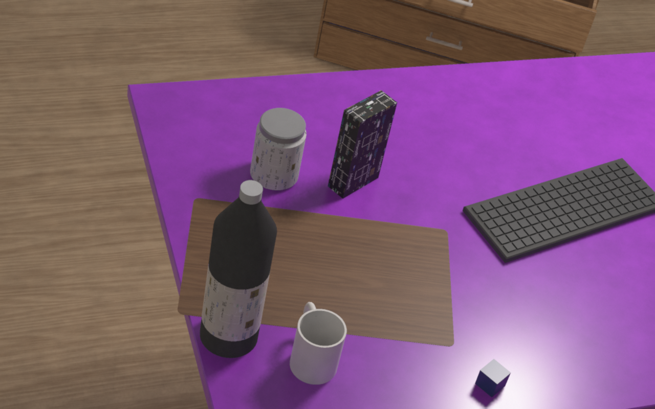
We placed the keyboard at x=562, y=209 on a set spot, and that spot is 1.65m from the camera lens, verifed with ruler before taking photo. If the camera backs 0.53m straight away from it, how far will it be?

2.18m

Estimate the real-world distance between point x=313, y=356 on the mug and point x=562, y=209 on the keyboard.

0.46m

